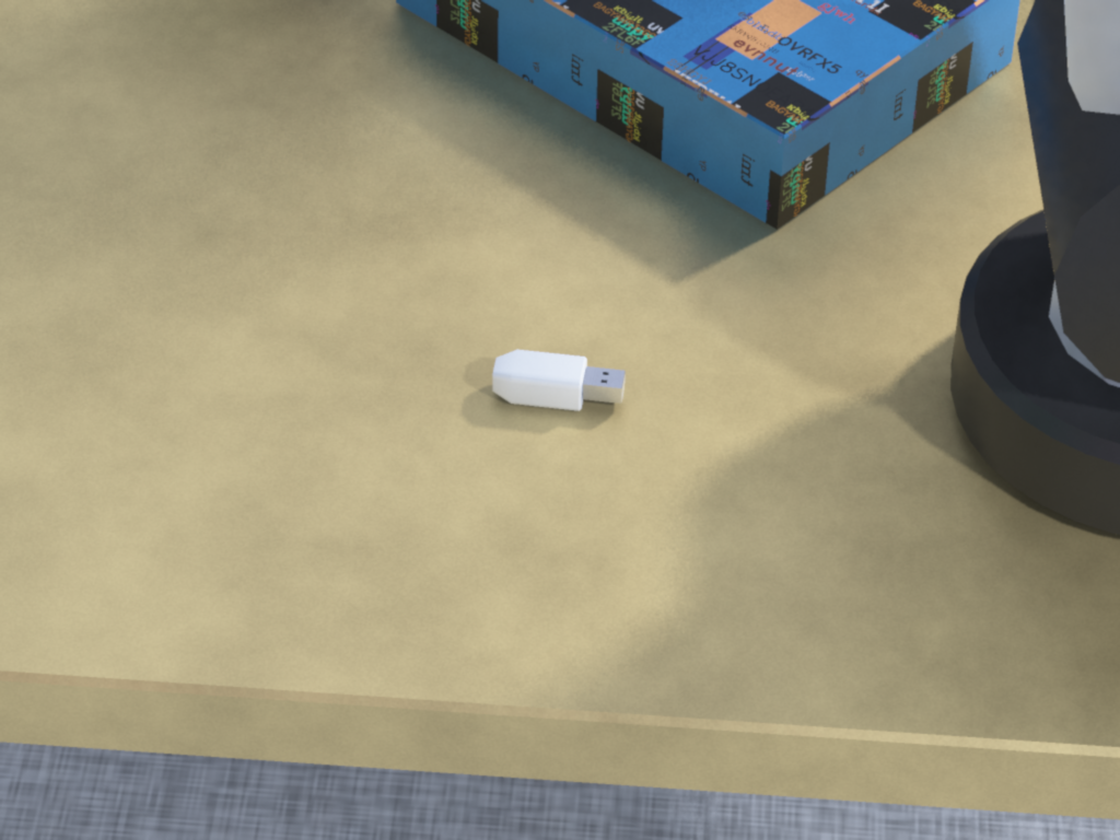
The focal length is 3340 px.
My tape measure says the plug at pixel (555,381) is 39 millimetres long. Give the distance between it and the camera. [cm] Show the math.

True span = 3.9 cm (from the question)
Edge pixels: (493, 374), (624, 388)
Span in the image = √((624 − 493)² + (388 − 374)²) = 132 px
Distance = focal length × true span ÷ span in the image = 3340 × 3.9 ÷ 132 = 98.7 cm
